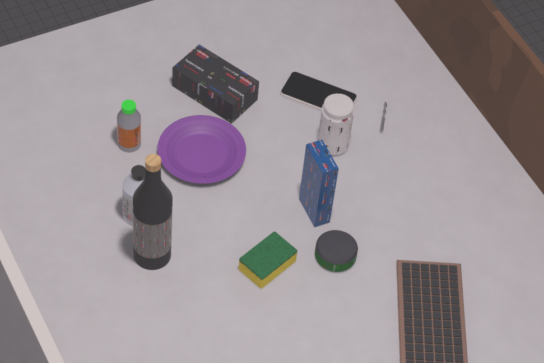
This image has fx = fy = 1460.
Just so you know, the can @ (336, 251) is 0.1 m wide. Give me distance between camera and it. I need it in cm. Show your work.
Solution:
Physical size = 10.0 cm (given)
Endpoints: (315, 246), (356, 255)
Size in pixels = √((356 − 315)² + (255 − 246)²) = 42 px
Depth = focal length × physical size / size in pixels = 1460 × 10.0 / 42 = 347.6 cm
